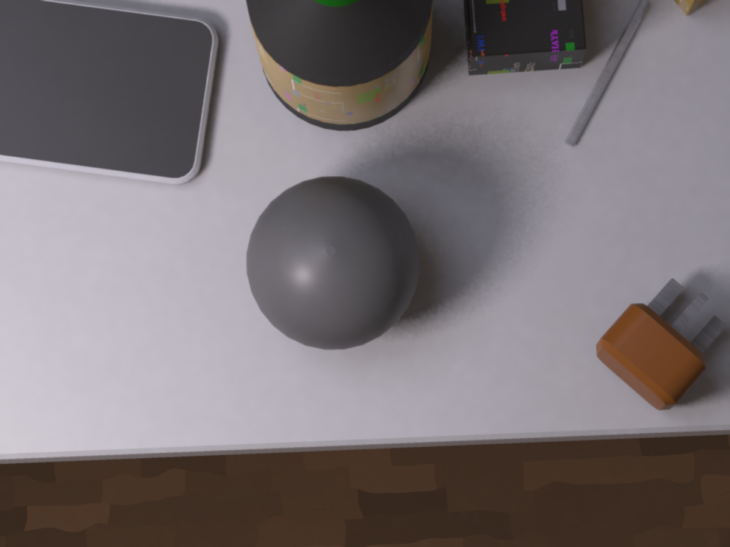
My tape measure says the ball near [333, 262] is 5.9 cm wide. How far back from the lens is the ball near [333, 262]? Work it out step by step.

True size = 5.9 cm (given)
Edges: (246, 263), (419, 263)
Apparent size = 419 - 246 = 173 px
Focal length ≈ 2750 px
Distance from the camera = focal length × true size / apparent size = 2750 × 5.9 / 173 = 93.8 cm
